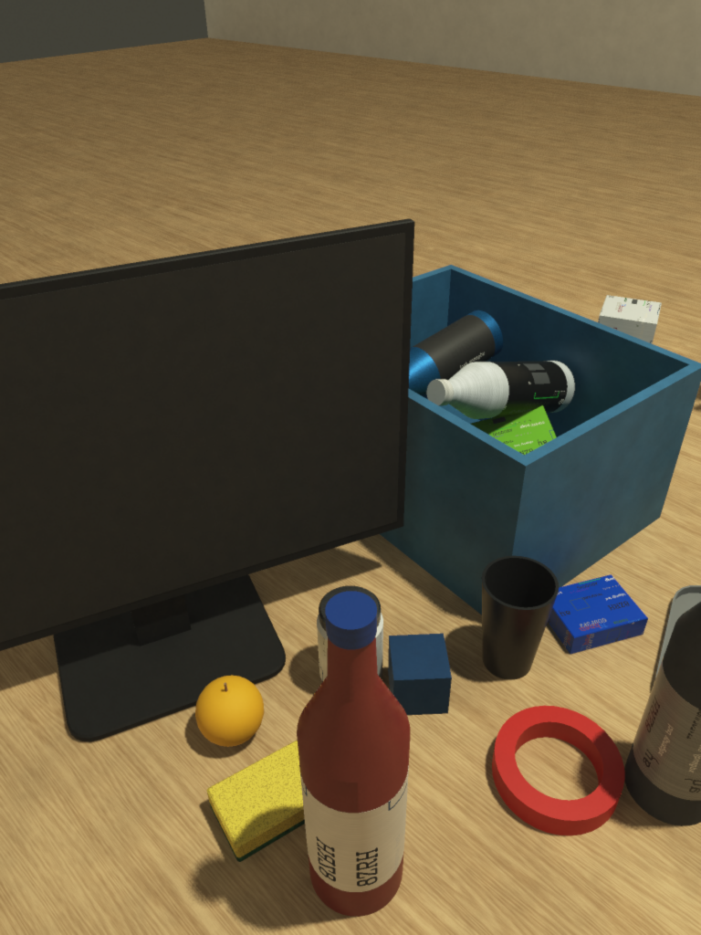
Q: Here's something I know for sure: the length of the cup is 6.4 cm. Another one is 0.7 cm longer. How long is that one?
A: 7.1 cm
